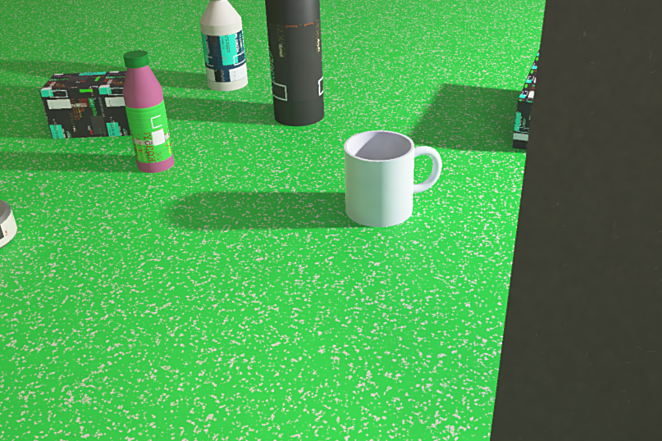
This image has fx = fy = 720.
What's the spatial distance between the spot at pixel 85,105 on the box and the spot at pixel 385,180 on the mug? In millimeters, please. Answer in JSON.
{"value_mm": 490}
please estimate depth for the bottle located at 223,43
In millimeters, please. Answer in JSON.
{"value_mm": 1143}
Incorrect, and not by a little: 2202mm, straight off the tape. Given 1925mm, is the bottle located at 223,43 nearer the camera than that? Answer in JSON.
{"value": false}
